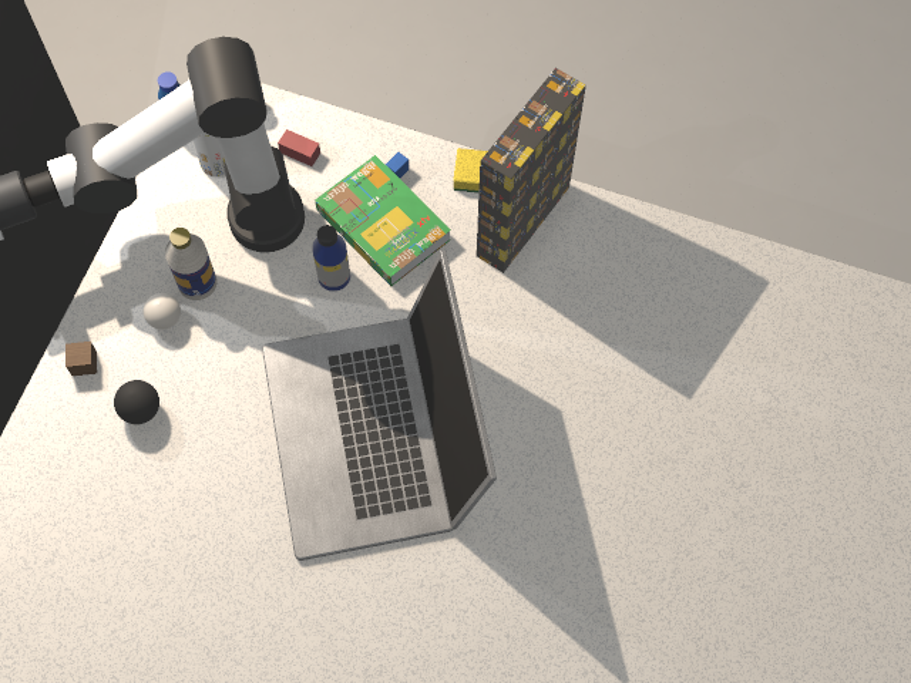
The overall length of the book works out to 0.6 ft.
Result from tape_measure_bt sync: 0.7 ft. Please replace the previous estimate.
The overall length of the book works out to 0.7 ft.
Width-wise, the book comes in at 0.5 ft.
